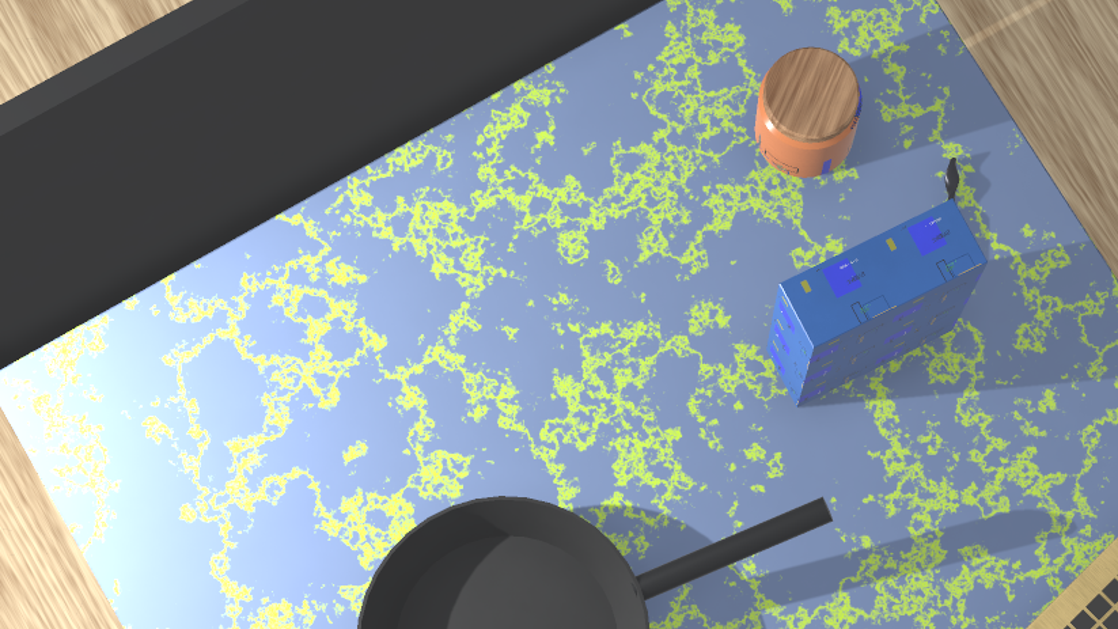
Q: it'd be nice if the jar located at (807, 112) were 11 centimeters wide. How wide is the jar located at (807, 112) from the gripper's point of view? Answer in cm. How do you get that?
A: Distance: about 186.9 cm
Edge pixels: (758, 105), (858, 119)
Size in pixels = sqrt((858 - 758)^2 + (119 - 105)^2) = 101 px
Focal length: about 2260 px
Real size = distance * size in pixels / focal length = 186.9 * 101 / 2260 = 8.4 cm
